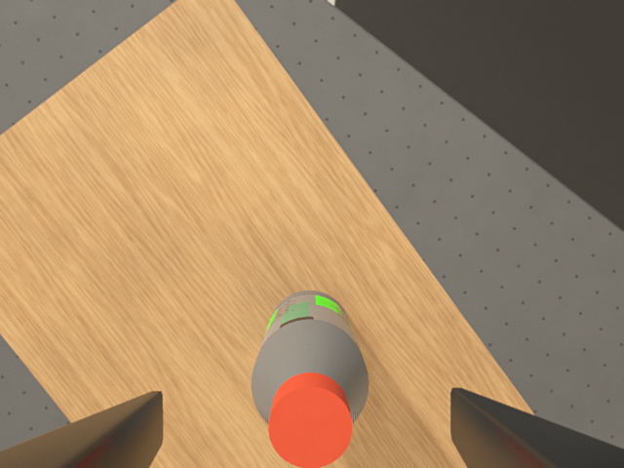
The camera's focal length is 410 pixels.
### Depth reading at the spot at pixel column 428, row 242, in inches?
10.4 in

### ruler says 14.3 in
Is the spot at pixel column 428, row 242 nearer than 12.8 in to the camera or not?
No

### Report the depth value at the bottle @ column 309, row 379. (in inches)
8.2 in

